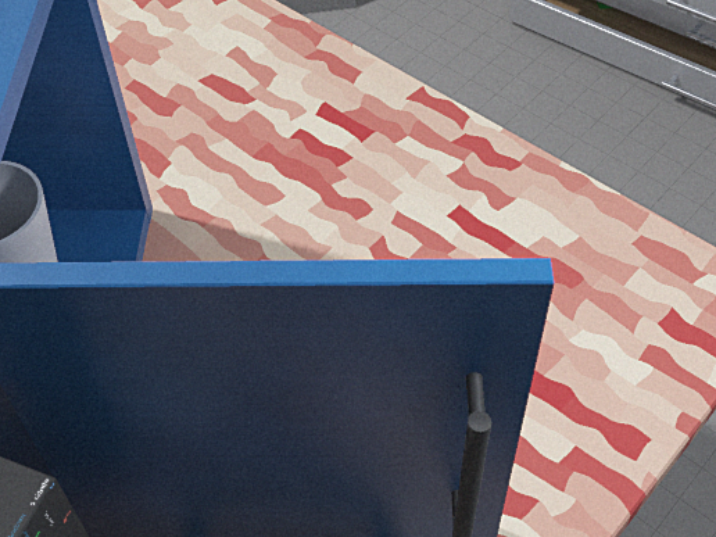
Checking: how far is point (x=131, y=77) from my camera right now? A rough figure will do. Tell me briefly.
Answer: It's roughly 95 centimeters from the lens.
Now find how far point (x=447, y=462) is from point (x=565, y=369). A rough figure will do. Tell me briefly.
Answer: Around 20 centimeters, point to point.
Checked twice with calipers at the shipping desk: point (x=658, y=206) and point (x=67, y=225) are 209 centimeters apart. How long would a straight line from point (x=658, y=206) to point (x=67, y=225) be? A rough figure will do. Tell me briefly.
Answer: 209 centimeters
